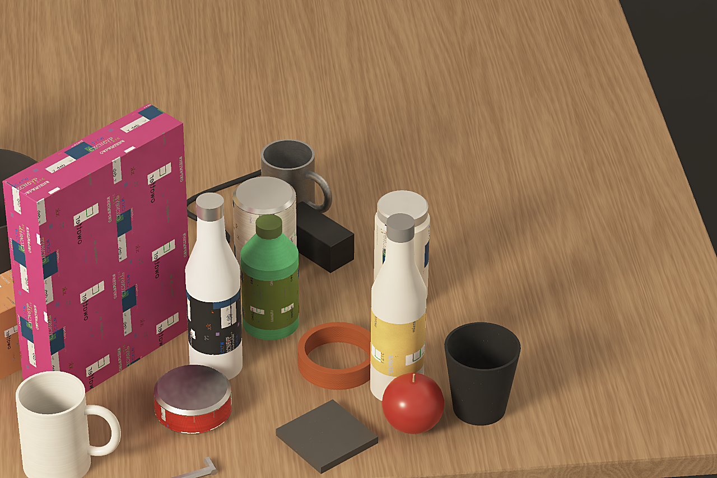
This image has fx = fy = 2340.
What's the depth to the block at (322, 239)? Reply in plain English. I'd estimate 2.78 m.
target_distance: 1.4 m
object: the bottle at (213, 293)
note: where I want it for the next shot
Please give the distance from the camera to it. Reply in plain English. Roughly 2.55 m.
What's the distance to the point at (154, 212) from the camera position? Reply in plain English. Close to 2.57 m.
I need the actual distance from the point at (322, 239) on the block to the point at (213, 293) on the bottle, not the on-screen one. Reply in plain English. approx 0.26 m
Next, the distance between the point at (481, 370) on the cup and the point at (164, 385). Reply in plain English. They're about 0.35 m apart.
